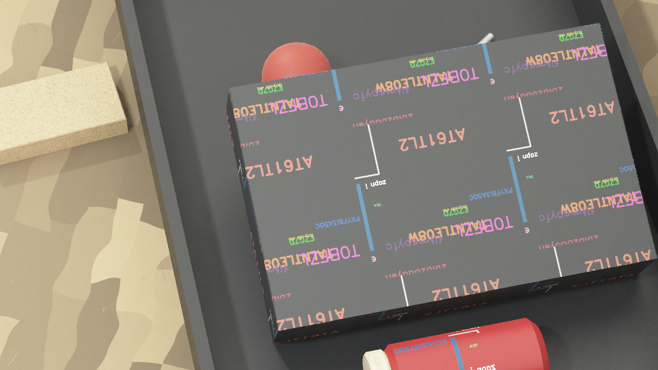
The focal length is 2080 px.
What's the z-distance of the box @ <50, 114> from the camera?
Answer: I'd say 1.73 m.
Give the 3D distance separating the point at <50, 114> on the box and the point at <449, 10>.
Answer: Around 0.36 m, point to point.
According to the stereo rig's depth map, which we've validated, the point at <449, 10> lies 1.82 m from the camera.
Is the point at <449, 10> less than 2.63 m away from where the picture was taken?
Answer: yes
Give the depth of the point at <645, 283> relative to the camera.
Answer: The camera is 1.67 m from the point at <645, 283>.
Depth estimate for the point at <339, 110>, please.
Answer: Depth: 1.62 m.
